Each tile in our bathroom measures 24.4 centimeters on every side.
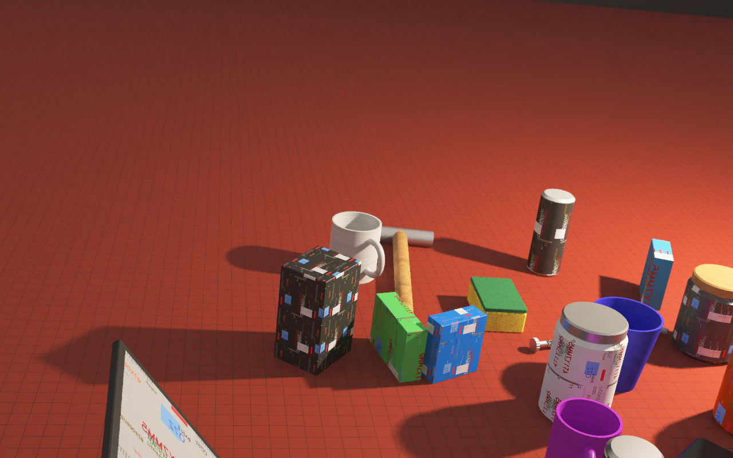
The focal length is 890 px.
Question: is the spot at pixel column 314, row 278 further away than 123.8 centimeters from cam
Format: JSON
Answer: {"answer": false}

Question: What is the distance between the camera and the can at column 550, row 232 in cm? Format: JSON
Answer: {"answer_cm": 139.5}

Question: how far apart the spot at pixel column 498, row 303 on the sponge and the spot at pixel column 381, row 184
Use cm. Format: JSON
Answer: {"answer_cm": 54.5}

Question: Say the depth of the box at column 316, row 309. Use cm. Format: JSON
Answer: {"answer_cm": 106.2}

